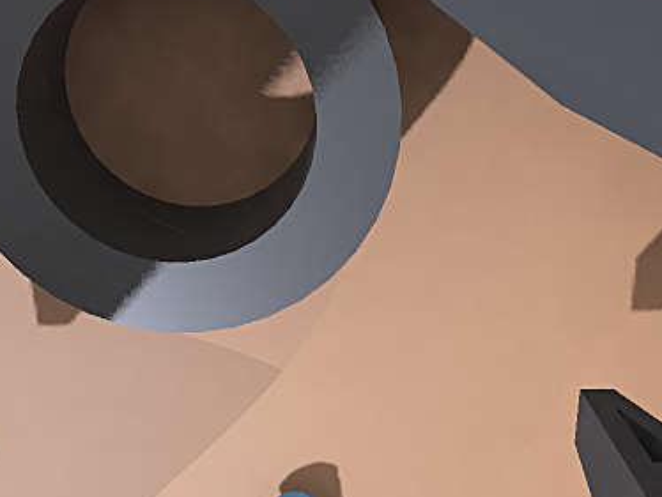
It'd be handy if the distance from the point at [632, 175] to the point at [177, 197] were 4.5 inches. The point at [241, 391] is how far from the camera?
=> Around 5.2 inches.
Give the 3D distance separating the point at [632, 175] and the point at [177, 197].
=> Around 2.3 inches.
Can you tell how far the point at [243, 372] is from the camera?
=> Around 5.2 inches.
